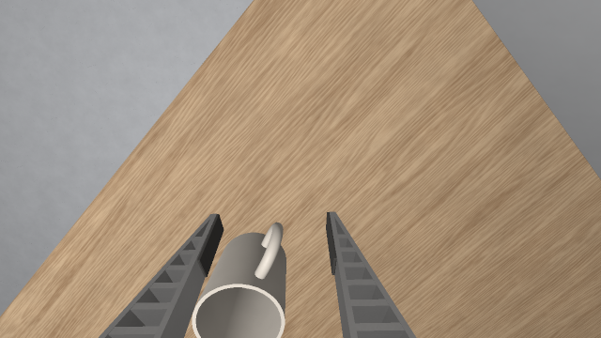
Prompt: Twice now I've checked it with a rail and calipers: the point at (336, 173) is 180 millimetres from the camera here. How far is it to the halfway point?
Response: 90 millimetres.

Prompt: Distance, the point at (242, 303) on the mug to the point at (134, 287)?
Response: Around 102 millimetres.

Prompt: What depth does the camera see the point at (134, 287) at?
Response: Around 196 millimetres.

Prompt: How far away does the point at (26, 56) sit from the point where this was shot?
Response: Around 672 millimetres.

